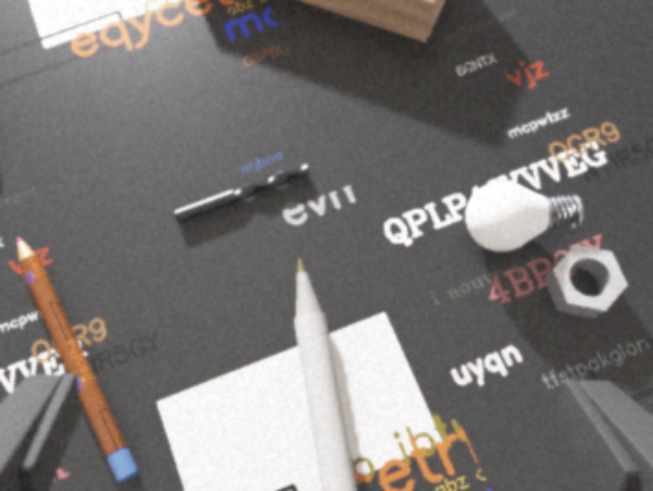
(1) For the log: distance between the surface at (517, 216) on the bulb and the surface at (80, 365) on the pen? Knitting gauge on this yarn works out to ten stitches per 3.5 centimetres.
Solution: They're about 19 centimetres apart.
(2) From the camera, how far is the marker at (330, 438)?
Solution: Looks like 26.5 centimetres.
